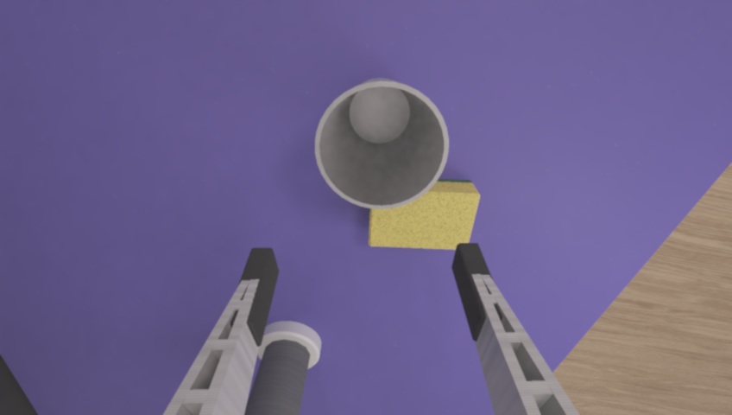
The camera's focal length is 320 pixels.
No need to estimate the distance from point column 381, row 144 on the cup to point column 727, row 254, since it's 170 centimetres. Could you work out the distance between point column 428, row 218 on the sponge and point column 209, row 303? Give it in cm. about 27.4 cm
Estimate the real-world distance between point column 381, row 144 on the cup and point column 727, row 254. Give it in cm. 170 cm
